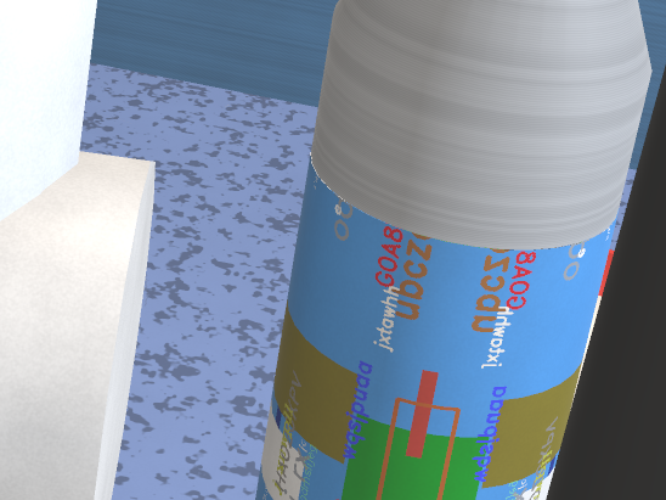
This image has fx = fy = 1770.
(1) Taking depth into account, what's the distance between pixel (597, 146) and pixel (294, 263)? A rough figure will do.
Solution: about 0.09 m
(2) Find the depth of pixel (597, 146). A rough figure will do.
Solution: about 0.39 m
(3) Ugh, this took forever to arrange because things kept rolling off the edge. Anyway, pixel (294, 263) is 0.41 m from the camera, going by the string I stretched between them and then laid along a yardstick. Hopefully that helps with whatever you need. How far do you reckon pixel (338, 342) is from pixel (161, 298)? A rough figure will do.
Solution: about 0.23 m
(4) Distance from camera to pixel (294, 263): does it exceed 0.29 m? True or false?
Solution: true
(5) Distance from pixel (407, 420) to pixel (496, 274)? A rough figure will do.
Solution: about 0.04 m
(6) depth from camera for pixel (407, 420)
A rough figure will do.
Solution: about 0.39 m
